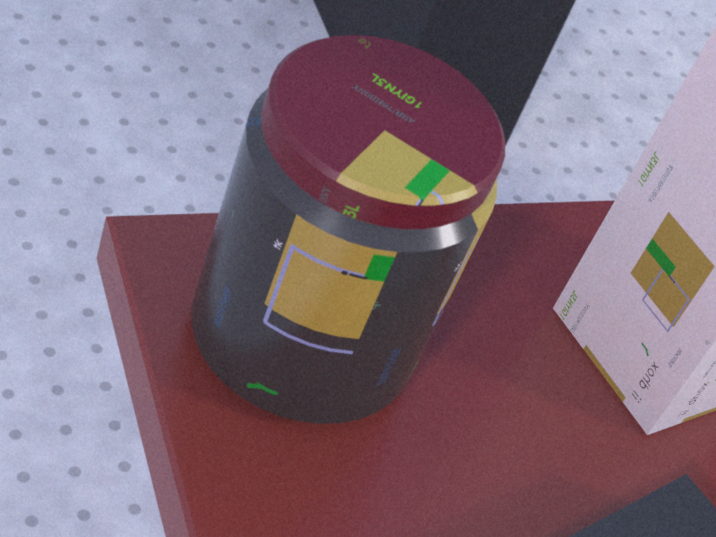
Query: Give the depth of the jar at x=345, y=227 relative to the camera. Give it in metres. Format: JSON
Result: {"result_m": 0.45}
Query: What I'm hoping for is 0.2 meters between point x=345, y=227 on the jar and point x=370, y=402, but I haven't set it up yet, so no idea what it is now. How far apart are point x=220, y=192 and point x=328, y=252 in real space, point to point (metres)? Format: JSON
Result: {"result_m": 1.12}
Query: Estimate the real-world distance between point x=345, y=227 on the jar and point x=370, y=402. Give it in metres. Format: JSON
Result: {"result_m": 0.09}
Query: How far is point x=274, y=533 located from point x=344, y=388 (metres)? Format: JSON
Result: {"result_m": 0.06}
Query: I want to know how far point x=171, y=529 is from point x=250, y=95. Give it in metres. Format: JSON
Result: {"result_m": 1.23}
